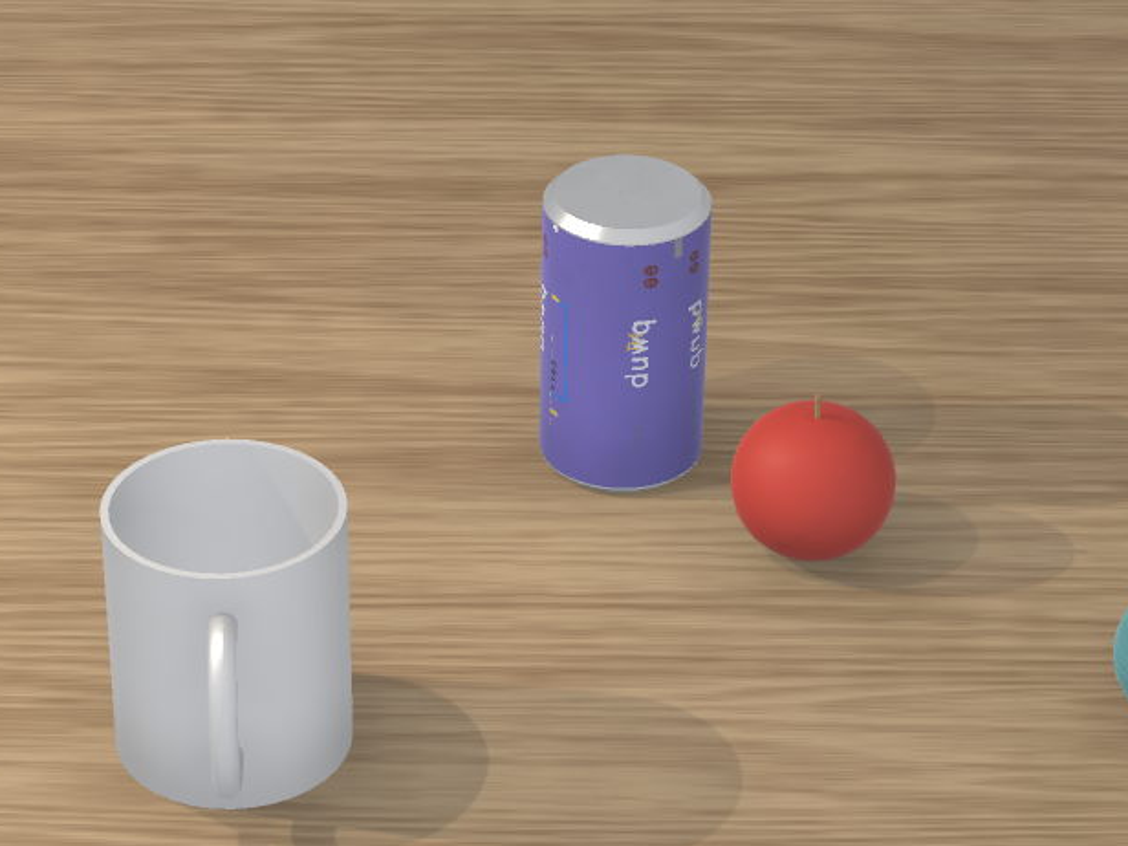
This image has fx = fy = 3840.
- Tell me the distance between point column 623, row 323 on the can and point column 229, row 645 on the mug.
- around 0.8 feet
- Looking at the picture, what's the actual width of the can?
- around 0.2 feet
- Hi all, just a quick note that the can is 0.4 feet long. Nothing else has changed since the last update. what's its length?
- 0.4 feet
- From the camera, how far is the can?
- around 4.5 feet
